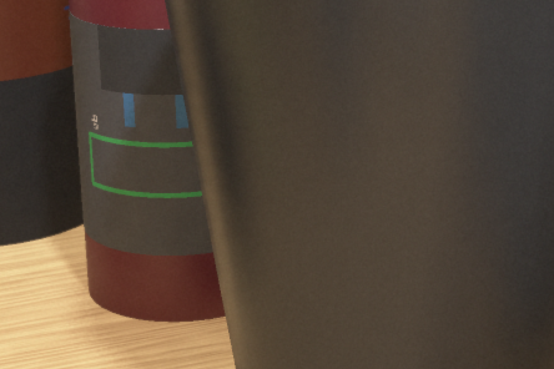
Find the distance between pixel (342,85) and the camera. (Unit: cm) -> 24
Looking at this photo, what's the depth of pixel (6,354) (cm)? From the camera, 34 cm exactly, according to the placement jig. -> 34
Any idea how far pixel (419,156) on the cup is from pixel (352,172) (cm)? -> 1
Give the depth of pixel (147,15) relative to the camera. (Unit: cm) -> 33
